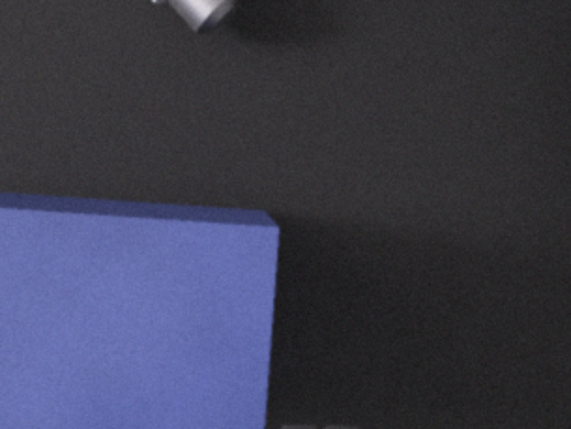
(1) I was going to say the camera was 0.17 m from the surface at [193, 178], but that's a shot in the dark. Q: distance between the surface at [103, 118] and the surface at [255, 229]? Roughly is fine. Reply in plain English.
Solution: The vector from the surface at [103, 118] to the surface at [255, 229] has a length of 0.07 m.
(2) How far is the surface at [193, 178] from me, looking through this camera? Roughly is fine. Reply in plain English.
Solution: In camera coordinates, the surface at [193, 178] has a depth of 0.19 m.
